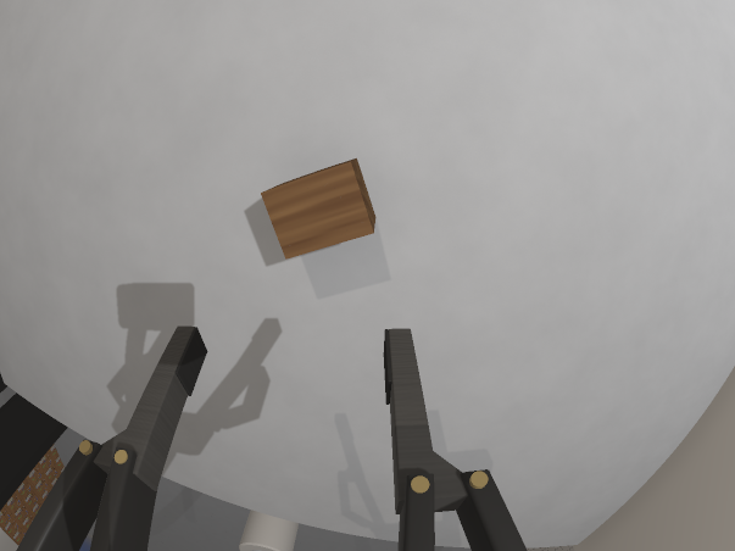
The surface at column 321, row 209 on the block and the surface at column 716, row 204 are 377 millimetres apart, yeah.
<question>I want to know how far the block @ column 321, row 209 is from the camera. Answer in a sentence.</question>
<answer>In camera coordinates, the block @ column 321, row 209 has a depth of 214 millimetres.</answer>
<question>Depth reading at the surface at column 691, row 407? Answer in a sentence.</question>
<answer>The range from the camera to the surface at column 691, row 407 is 325 millimetres.</answer>
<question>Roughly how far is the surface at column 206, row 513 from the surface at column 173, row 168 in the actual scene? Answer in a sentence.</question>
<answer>The direct distance between the surface at column 206, row 513 and the surface at column 173, row 168 works out to 2445 millimetres.</answer>
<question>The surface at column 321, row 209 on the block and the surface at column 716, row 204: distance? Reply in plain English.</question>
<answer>Straight-line distance, the surface at column 321, row 209 on the block to the surface at column 716, row 204: 377 millimetres.</answer>
